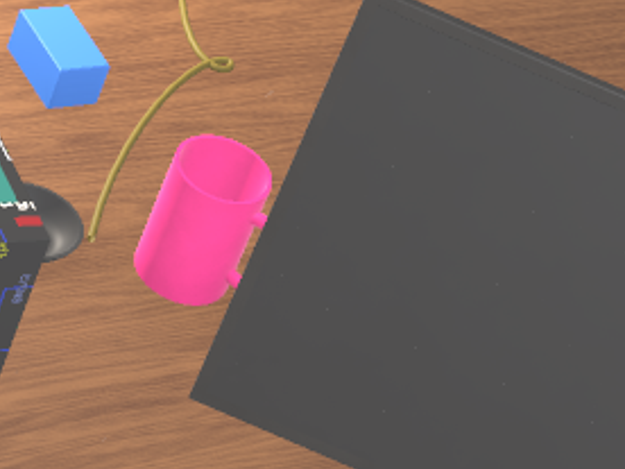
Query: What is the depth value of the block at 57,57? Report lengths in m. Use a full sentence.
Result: The block at 57,57 has a depth from the camera of 1.97 m.
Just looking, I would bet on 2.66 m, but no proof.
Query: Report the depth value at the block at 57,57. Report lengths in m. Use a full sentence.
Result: The camera is separated from the block at 57,57 by 1.97 m.
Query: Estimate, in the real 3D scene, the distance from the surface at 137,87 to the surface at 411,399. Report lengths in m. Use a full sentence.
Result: The segment joining the surface at 137,87 and the surface at 411,399 has a length of 0.48 m.
